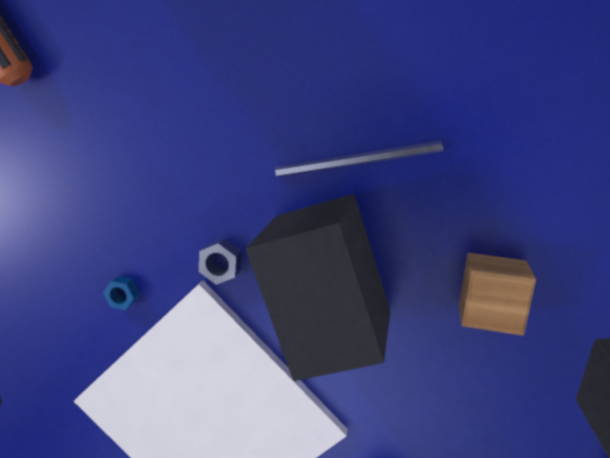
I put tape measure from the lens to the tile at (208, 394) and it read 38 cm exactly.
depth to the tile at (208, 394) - 38 cm
